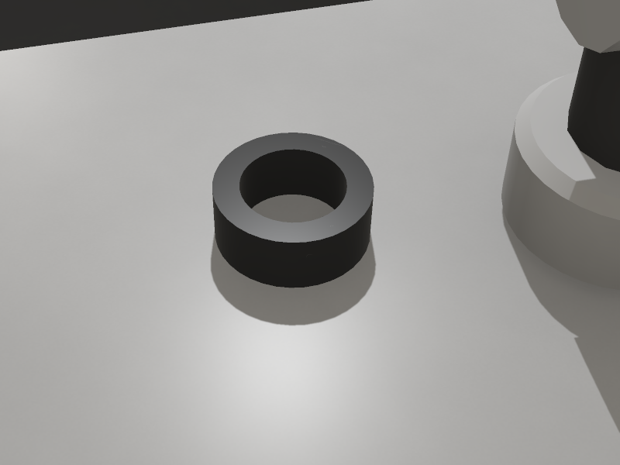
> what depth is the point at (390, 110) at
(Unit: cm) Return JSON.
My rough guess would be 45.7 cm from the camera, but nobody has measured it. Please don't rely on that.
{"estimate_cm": 37.7}
